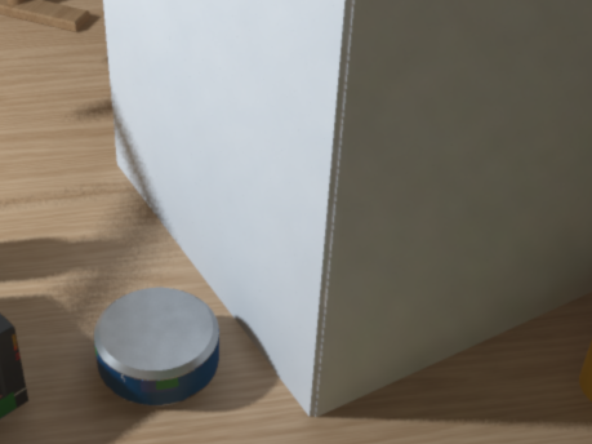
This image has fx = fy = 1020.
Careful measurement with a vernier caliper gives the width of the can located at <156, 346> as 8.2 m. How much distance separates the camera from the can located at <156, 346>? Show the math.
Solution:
8.2 m can't be right, so I'll go by the picture.
Actual span ≈ 8.2 cm
Endpoints: (96, 347), (218, 347)
Span in the image = 218 − 96 = 122 px
Distance = focal length × actual span / span in the image = 1020 × 8.2 / 122 = 68.6 cm
